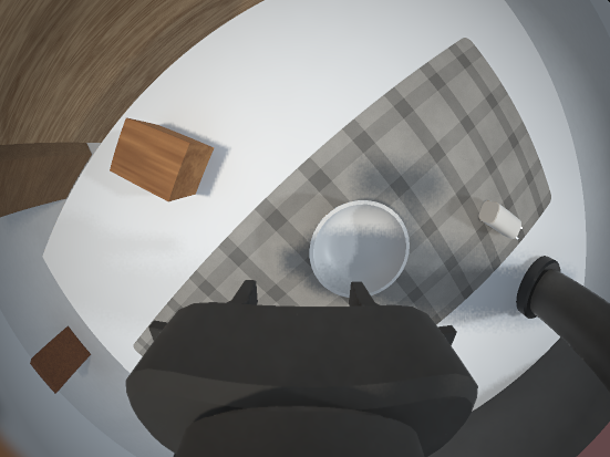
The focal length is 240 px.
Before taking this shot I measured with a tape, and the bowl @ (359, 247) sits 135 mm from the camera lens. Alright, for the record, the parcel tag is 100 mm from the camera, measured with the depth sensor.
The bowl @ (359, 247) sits 135 mm from the camera.
